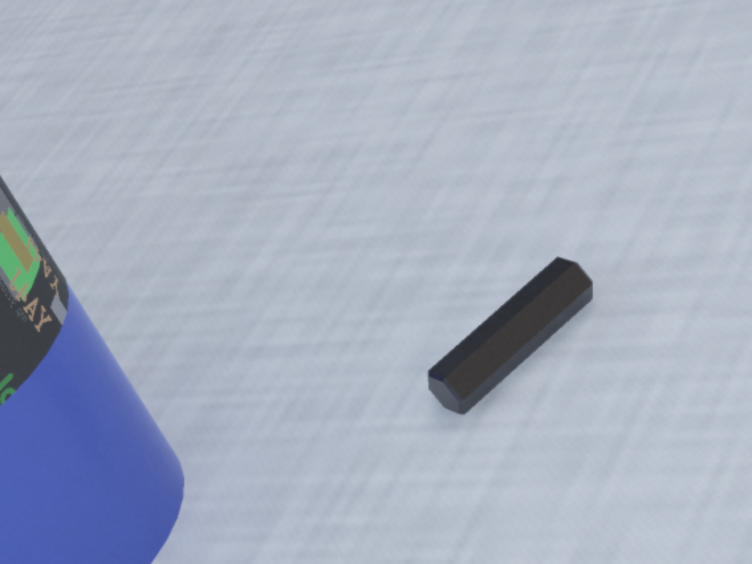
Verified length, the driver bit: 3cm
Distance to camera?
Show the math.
True size ≈ 3.0 cm (as stated)
Edges: (437, 400), (583, 270)
Size in pixels = √((583 - 437)² + (400 - 270)²) = 195 px
Focal length ≈ 2250 px
Depth = focal length × true size / size in pixels = 2250 × 3.0 / 195 = 34.6 cm
